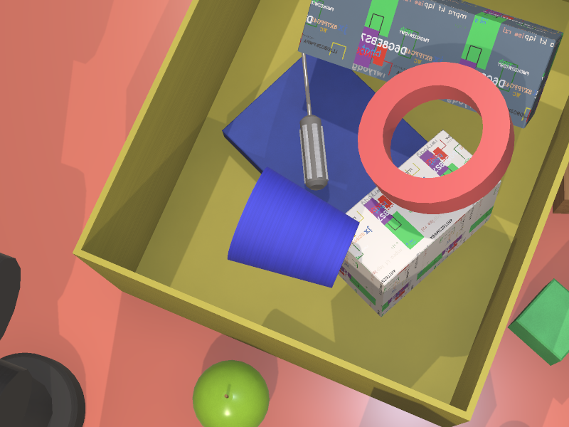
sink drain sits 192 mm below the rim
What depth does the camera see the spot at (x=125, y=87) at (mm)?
949 mm

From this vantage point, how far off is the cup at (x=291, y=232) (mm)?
731 mm

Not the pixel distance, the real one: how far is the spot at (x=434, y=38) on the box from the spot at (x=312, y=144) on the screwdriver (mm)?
137 mm

